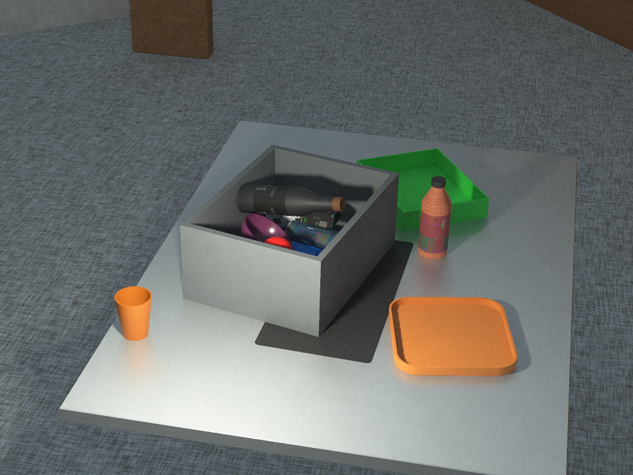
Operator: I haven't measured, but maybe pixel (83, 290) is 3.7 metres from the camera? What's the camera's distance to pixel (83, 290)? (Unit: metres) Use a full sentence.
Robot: Seen from the camera, pixel (83, 290) lies at a depth of 3.62 metres.
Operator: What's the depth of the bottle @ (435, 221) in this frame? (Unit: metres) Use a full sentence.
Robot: The camera sees the bottle @ (435, 221) at a depth of 2.48 metres.
